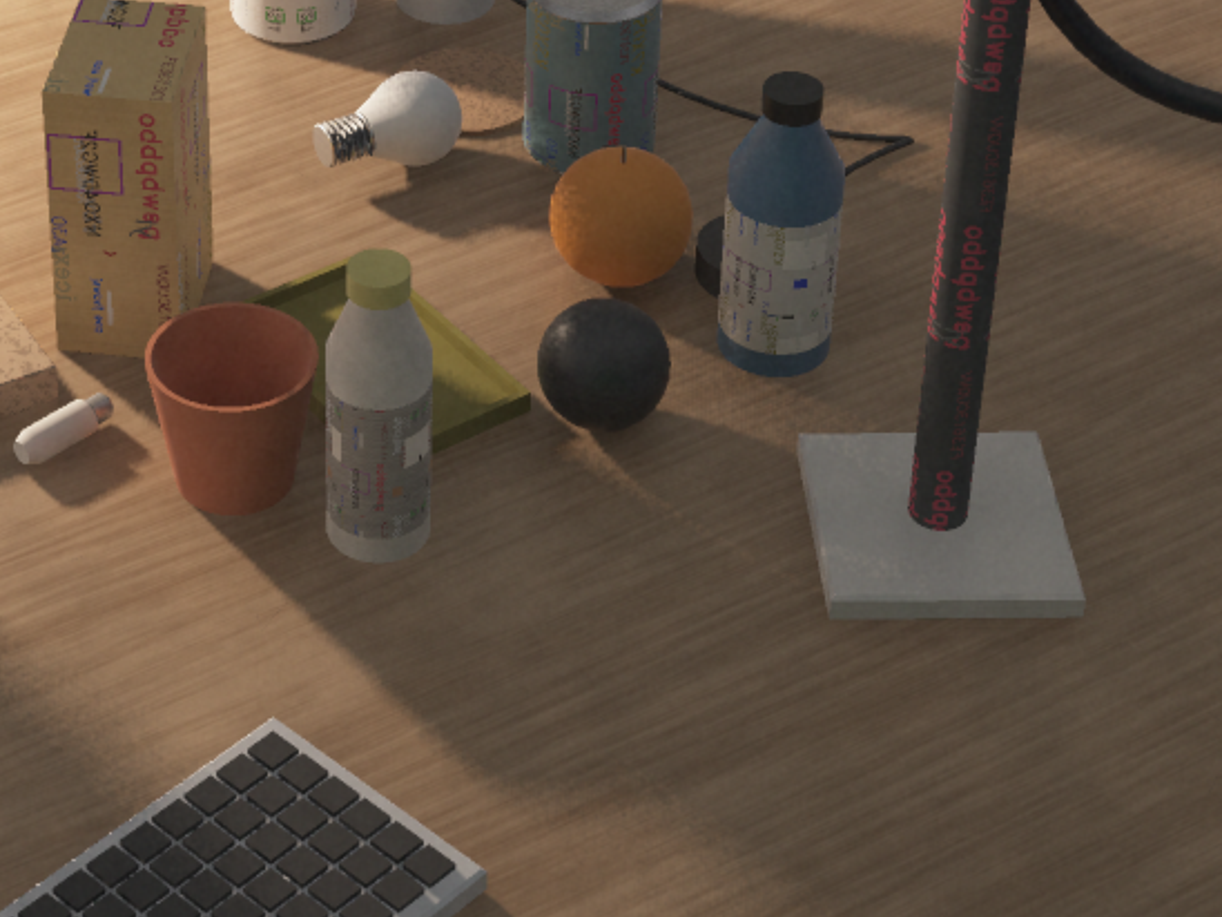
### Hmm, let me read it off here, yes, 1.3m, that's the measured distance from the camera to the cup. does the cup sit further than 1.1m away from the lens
yep

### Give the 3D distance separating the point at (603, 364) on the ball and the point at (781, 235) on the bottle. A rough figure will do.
approximately 0.1m

